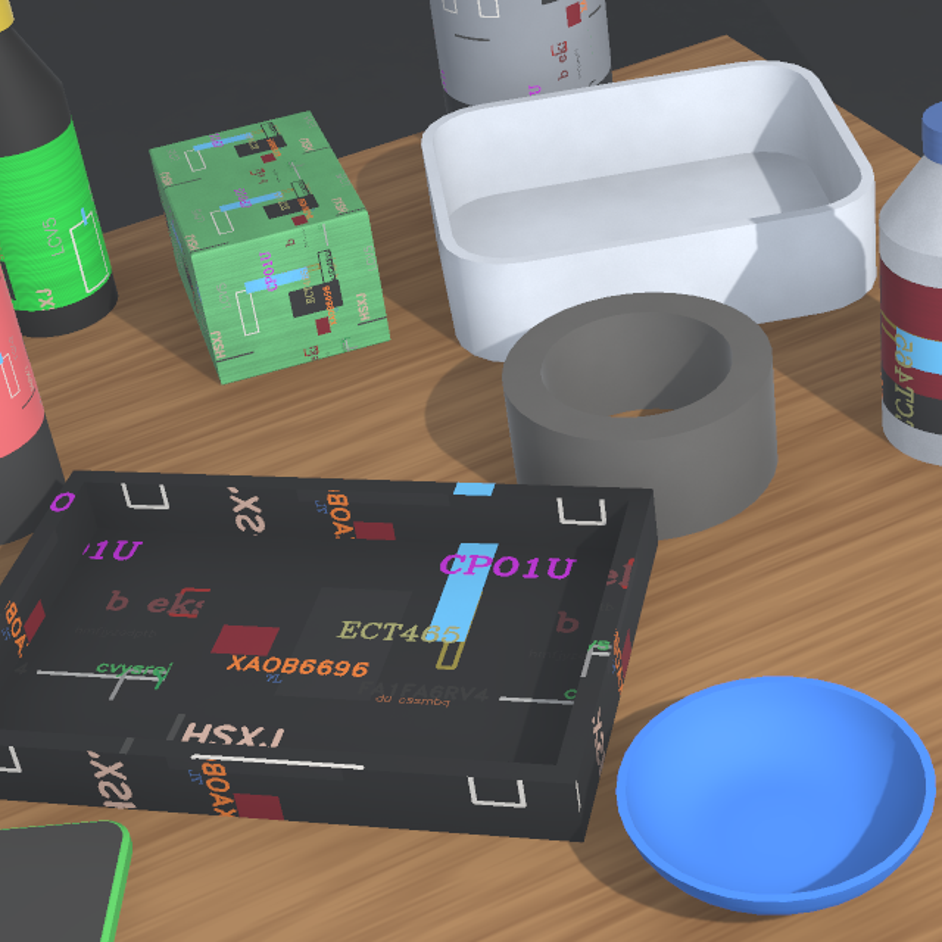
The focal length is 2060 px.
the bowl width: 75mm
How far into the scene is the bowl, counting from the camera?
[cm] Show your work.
True span = 7.5 cm (given)
Edges: (617, 796), (935, 796)
Apparent span = 935 − 617 = 318 px
Depth = focal length × true span ÷ apparent span = 2060 × 7.5 ÷ 318 = 48.6 cm
